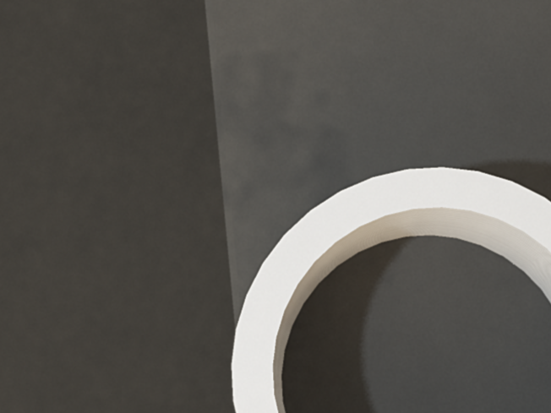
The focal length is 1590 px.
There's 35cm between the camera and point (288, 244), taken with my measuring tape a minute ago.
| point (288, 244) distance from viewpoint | 35cm |
